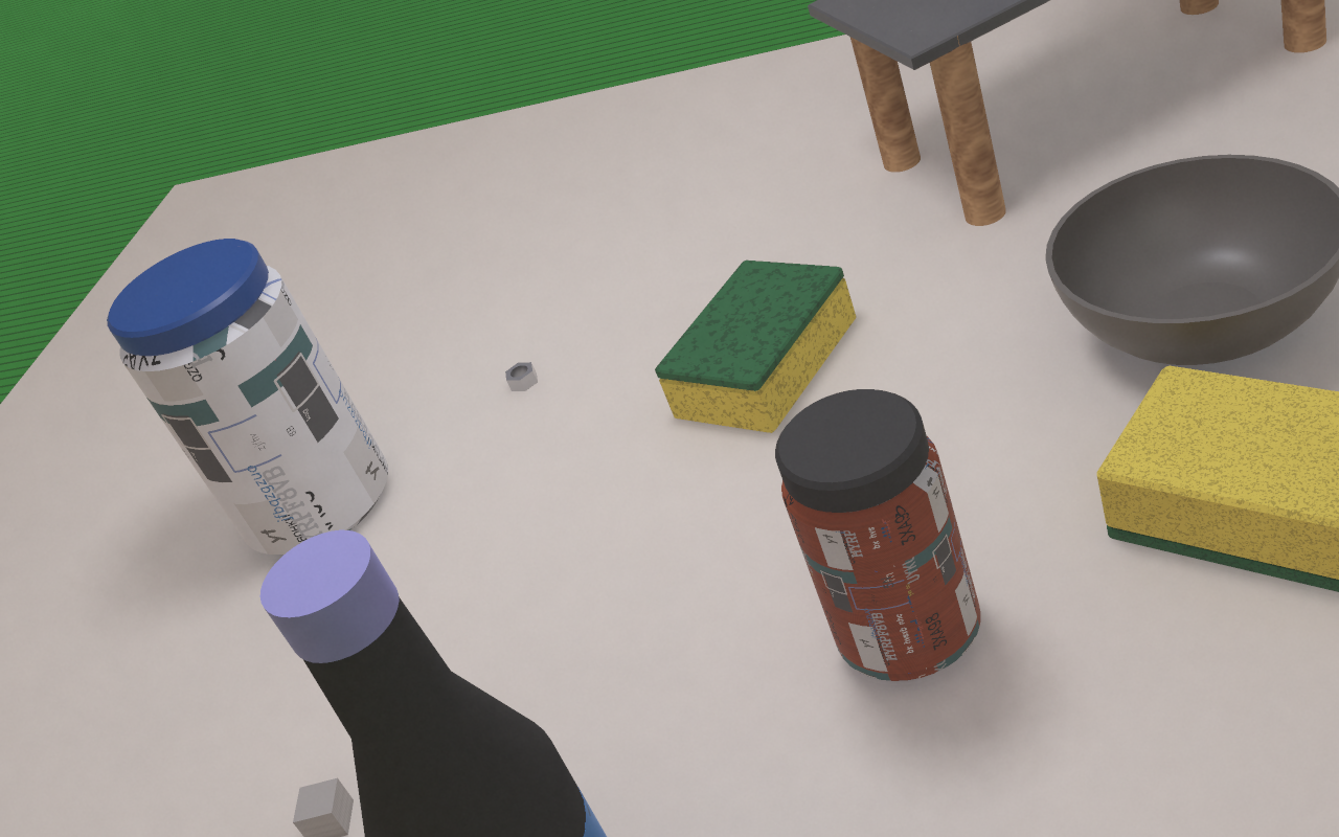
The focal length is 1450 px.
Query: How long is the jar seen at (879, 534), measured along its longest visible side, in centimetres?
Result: Approx. 11.7cm.
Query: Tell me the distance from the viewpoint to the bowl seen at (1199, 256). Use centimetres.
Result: Approx. 71.1cm.
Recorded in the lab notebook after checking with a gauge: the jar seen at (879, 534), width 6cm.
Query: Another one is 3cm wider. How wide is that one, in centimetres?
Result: 9cm.
